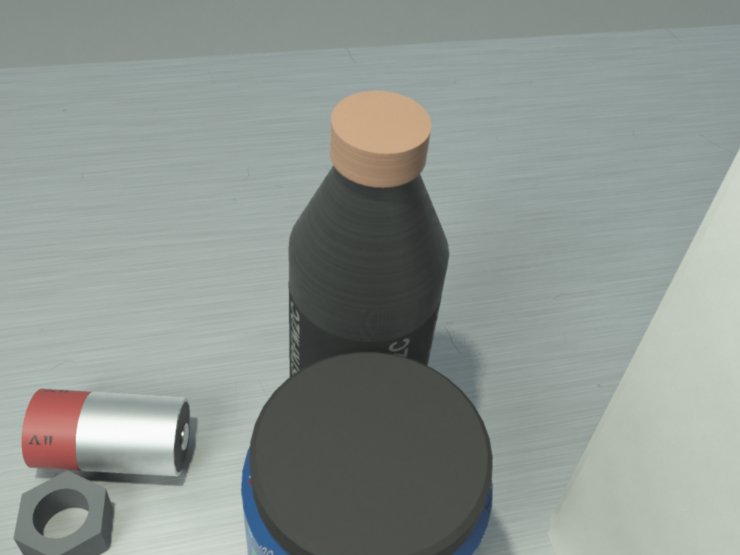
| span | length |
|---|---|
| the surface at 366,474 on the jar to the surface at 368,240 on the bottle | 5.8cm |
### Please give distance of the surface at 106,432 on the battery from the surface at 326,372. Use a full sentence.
As the crow flies, the surface at 106,432 on the battery to the surface at 326,372 is 9.7cm.

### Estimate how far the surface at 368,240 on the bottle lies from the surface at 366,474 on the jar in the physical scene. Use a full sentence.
The straight-line distance between the surface at 366,474 on the jar and the surface at 368,240 on the bottle is 5.8cm.

